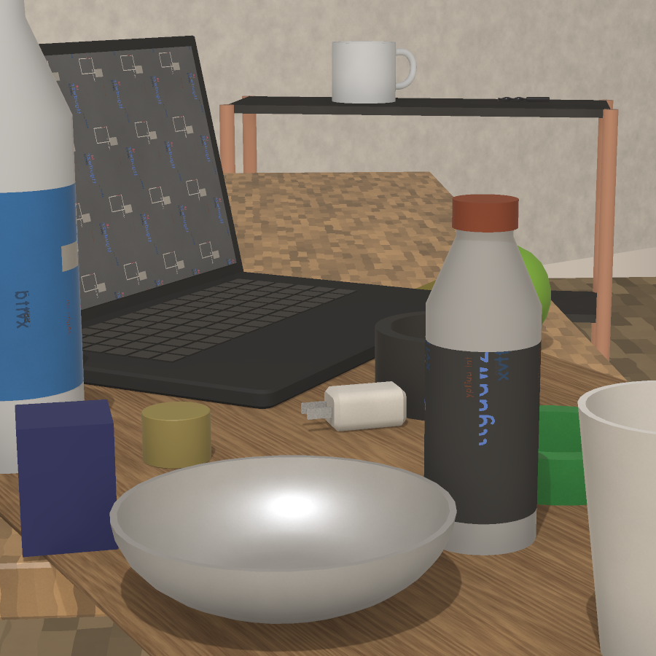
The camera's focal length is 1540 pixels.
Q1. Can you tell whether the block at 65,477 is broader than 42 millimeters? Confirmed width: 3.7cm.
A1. nope

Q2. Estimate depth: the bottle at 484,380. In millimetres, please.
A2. 591

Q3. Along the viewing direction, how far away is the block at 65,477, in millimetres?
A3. 600

